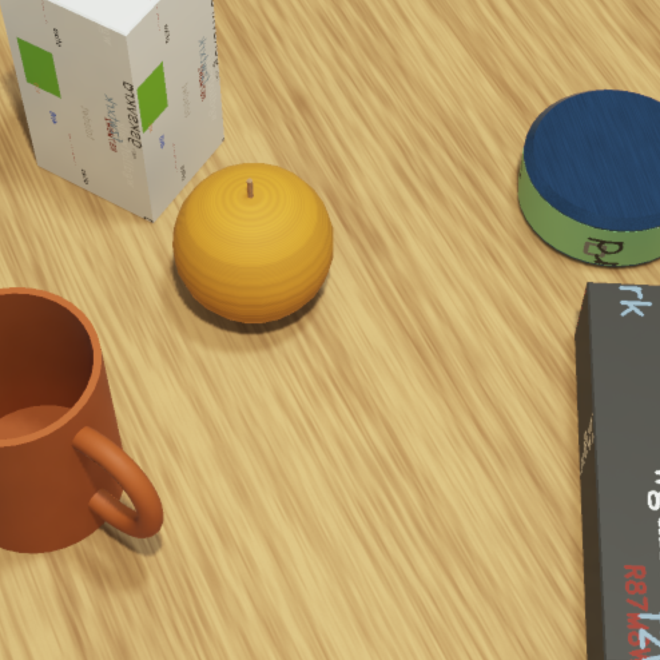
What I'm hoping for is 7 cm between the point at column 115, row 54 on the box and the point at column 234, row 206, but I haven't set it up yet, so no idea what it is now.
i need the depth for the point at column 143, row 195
about 71.3 cm

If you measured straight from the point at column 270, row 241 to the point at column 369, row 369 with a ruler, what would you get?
about 7.8 cm

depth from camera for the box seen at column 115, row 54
about 64 cm

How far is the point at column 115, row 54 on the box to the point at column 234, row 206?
about 8 cm

